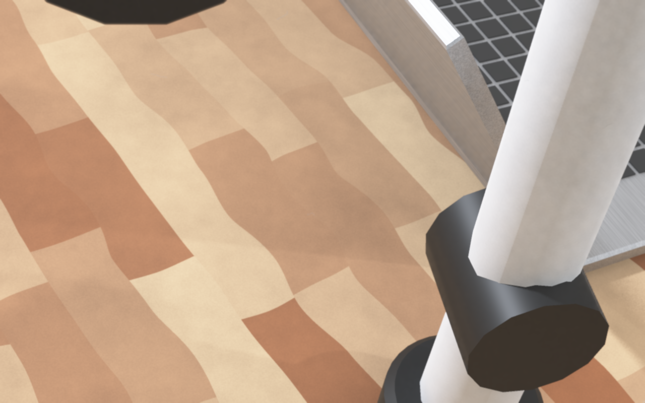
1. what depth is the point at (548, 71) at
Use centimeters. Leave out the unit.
35.2
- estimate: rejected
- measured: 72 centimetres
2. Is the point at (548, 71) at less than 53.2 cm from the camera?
No
